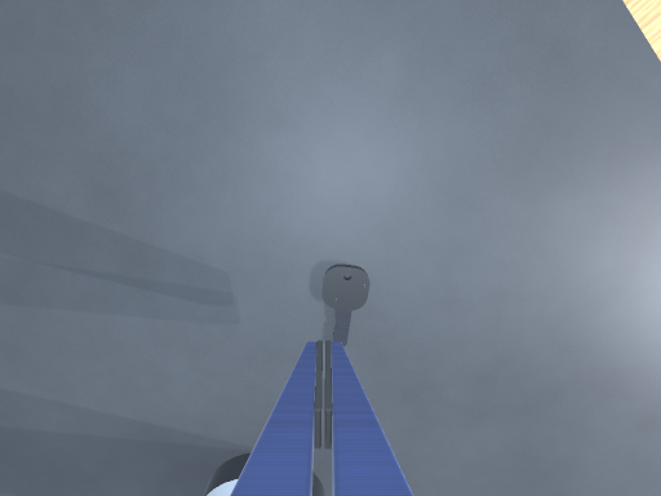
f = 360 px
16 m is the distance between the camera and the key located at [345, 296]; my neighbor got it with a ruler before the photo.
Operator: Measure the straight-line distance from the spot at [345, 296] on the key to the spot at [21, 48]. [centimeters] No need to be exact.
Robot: around 16 centimeters
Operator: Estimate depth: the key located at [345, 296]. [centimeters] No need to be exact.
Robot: 16 m can't be right. It looks like about 16 centimeters.
